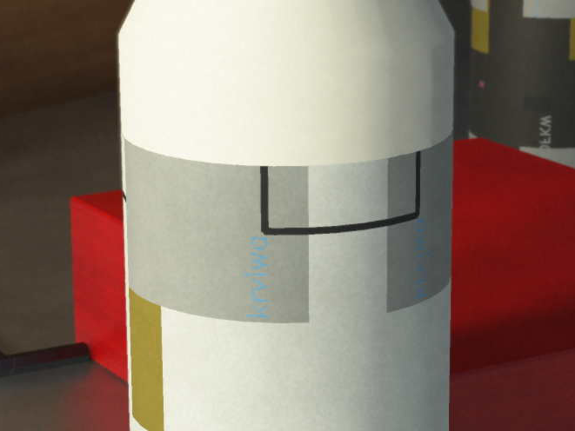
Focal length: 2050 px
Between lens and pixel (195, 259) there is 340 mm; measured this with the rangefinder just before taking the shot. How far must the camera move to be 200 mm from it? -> 140 mm
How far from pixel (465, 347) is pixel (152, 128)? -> 111 mm
